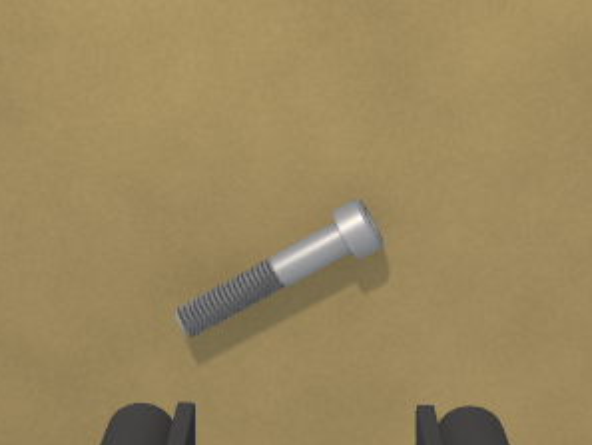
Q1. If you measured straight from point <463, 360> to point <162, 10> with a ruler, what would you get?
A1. 80mm

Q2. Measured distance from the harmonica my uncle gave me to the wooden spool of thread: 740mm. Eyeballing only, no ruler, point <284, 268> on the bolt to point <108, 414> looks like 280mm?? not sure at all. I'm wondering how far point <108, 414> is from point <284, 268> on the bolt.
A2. 44mm

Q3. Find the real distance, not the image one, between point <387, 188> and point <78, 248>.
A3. 55mm

